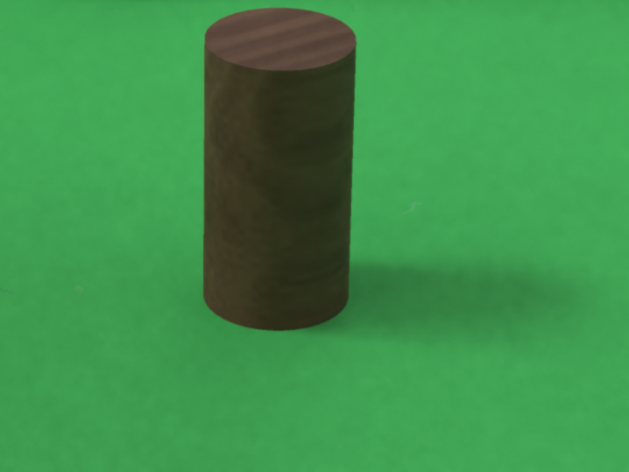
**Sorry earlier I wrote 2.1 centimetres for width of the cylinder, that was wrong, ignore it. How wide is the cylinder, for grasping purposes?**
3 centimetres

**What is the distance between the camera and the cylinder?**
59.5 centimetres

